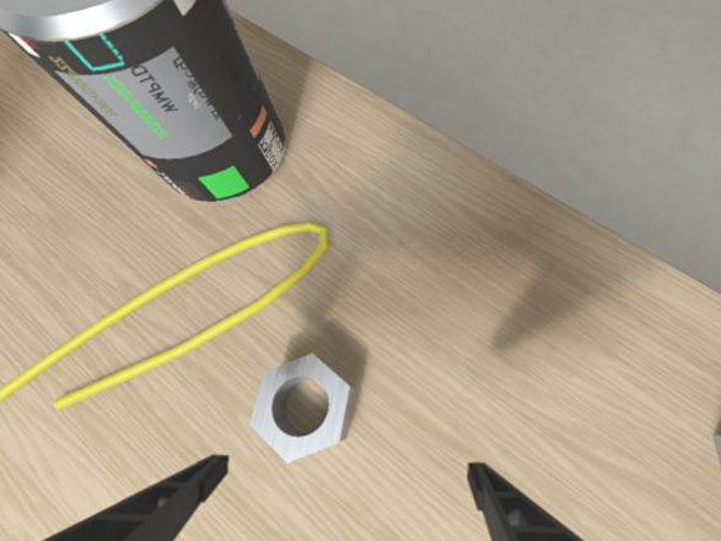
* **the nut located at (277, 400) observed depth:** 17.4 cm
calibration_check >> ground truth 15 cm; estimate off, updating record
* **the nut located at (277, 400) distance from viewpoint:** 15 cm
